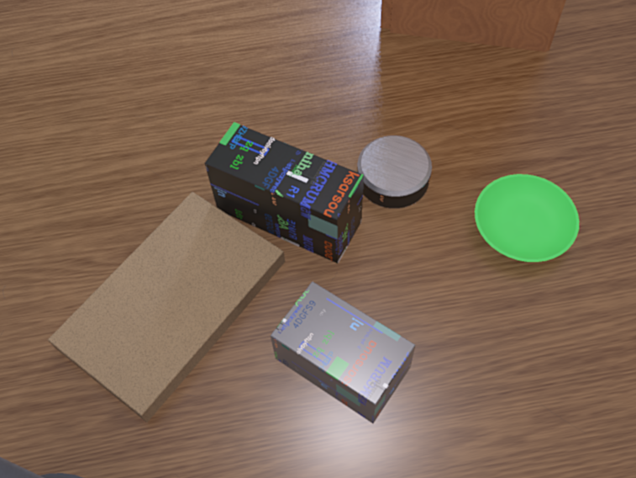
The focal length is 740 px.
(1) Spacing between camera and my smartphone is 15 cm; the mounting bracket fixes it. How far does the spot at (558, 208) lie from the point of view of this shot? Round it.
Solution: 83 cm
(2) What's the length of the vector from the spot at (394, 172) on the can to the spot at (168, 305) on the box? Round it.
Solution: 29 cm
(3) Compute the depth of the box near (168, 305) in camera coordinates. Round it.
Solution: 77 cm
